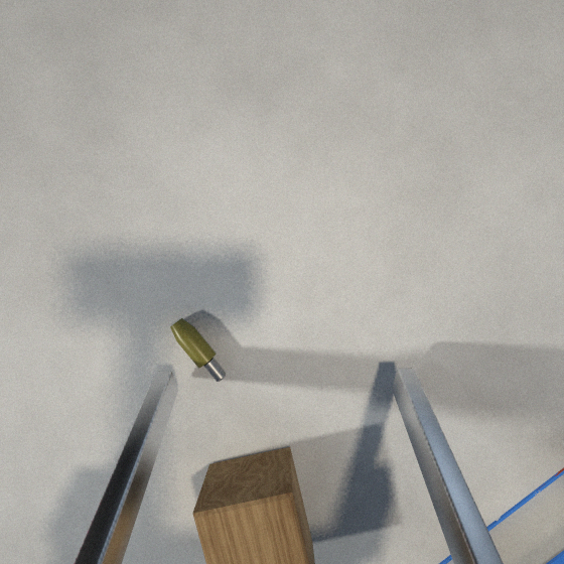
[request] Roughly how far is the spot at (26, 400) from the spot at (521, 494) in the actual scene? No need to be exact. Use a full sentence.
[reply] A straight line from the spot at (26, 400) to the spot at (521, 494) would be 25 centimetres long.
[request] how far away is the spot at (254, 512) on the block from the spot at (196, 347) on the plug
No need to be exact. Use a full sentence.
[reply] Taking depth into account, the spot at (196, 347) on the plug and the spot at (254, 512) on the block are 7 centimetres apart.
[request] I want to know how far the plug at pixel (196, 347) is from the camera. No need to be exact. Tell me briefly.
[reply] The depth of the plug at pixel (196, 347) is 14 centimetres.
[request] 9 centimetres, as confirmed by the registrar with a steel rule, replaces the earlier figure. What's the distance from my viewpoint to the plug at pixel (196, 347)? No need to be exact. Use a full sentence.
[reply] The distance between the lens and the plug at pixel (196, 347) is 9 centimetres.
